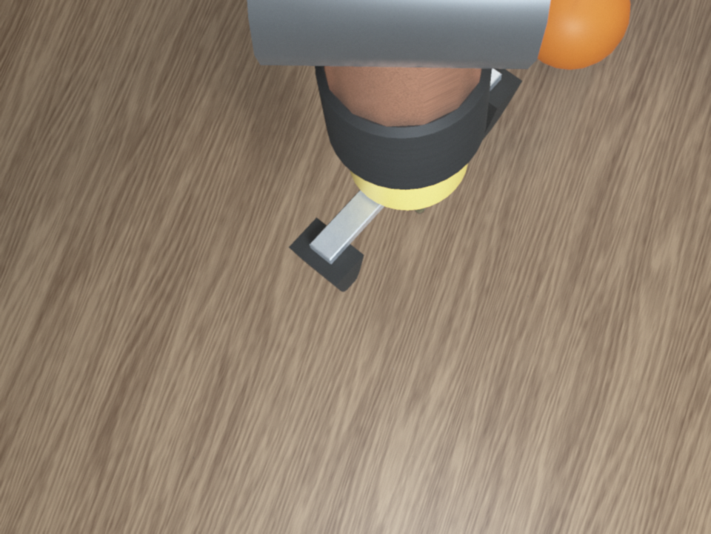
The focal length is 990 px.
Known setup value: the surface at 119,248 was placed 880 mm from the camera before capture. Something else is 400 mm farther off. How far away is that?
1280 mm
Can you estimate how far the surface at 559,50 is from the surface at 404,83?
about 431 mm
